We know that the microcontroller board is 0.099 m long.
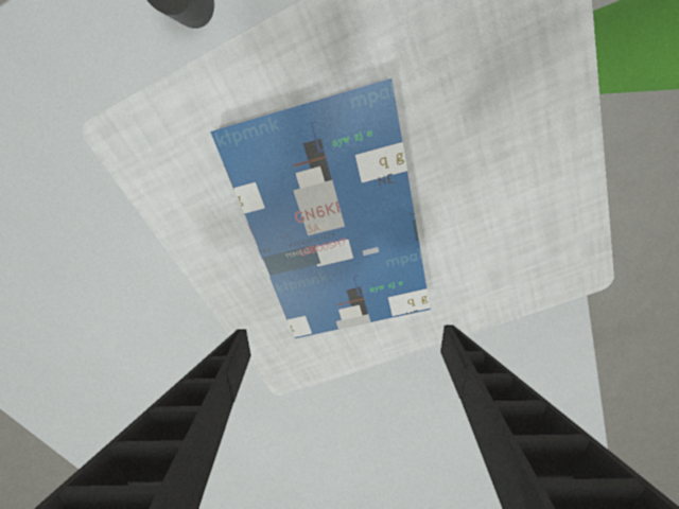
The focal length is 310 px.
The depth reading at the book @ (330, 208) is 0.233 m.
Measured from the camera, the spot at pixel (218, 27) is 0.202 m away.
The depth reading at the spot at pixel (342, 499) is 0.425 m.
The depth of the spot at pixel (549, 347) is 0.315 m.
